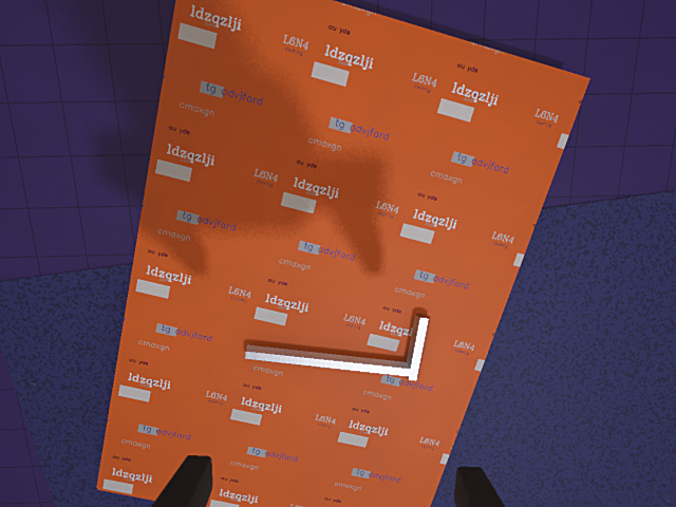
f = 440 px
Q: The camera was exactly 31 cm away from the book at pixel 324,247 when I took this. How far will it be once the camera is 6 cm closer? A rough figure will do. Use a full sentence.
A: It works out to 25 cm.
